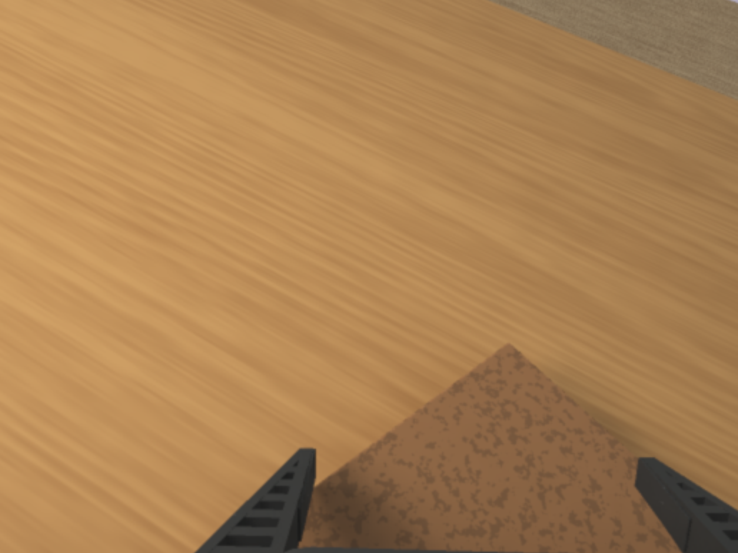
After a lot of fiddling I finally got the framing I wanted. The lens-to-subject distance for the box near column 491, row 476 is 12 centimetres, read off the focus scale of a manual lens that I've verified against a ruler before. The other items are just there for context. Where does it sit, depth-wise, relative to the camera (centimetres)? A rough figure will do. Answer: 12 centimetres.
